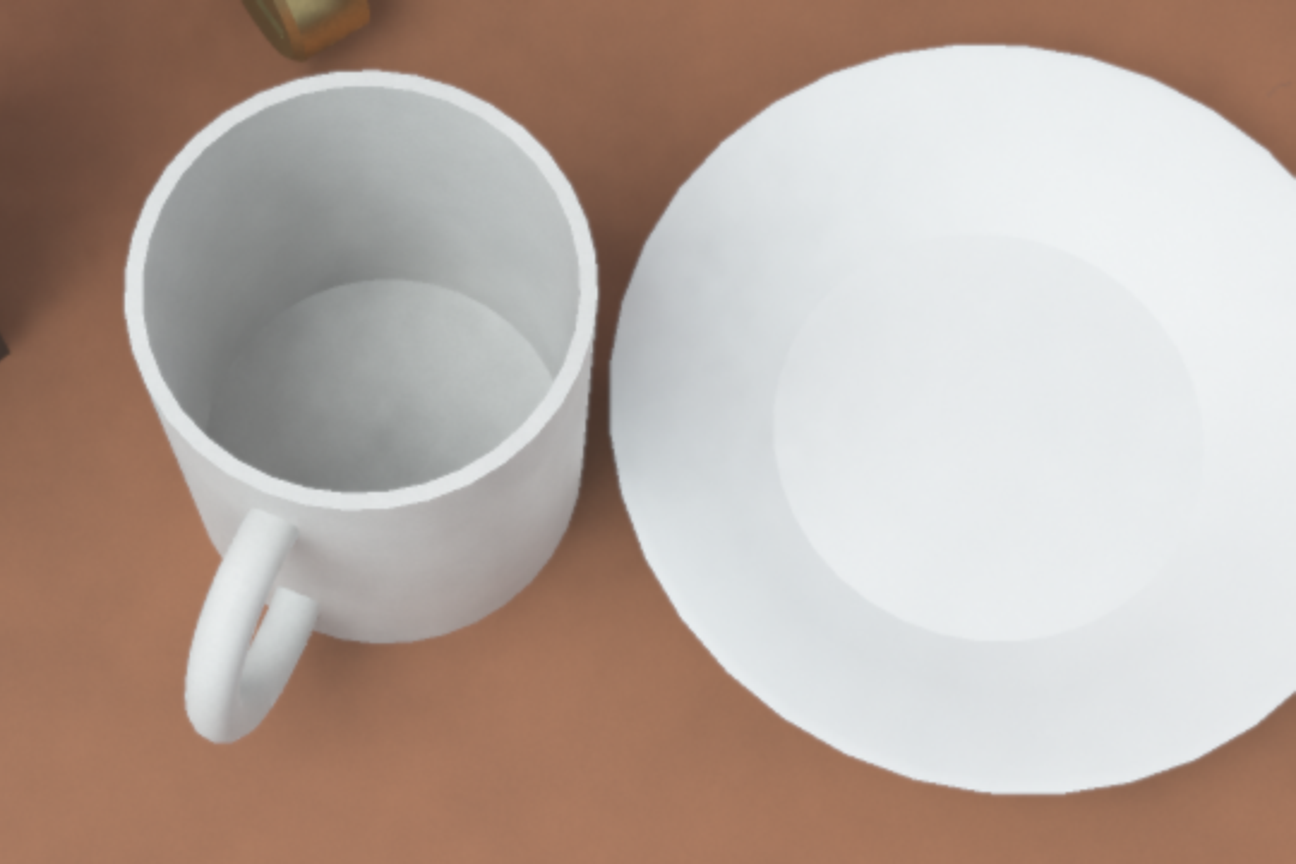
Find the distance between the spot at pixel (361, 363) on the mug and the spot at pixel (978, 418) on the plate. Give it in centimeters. approximately 13.3 centimeters
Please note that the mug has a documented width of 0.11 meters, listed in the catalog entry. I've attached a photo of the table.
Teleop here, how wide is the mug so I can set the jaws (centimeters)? 11 centimeters
